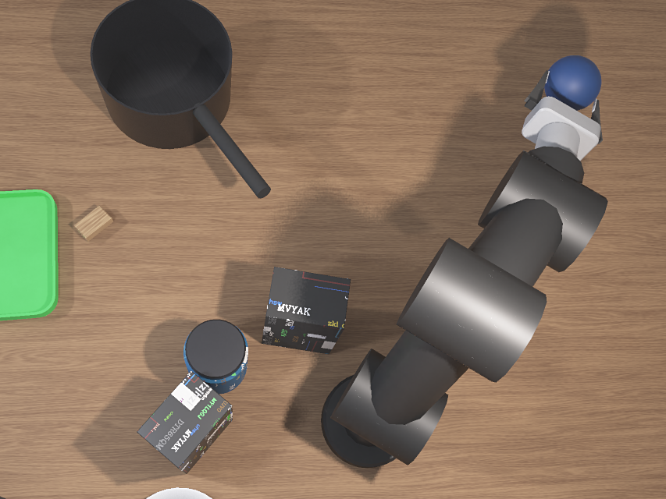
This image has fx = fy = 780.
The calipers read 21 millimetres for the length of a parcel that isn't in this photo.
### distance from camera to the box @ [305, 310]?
approximately 970 millimetres

